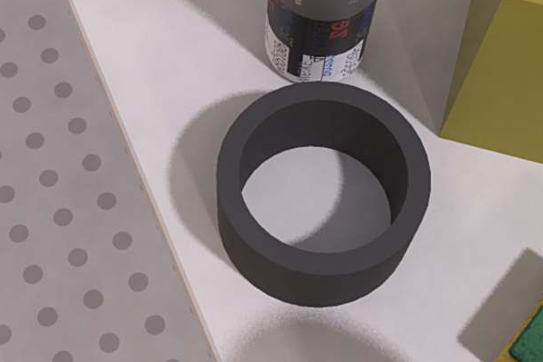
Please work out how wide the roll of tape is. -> Maybe 95 mm.
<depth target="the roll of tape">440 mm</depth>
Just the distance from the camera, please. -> The depth is 440 mm.
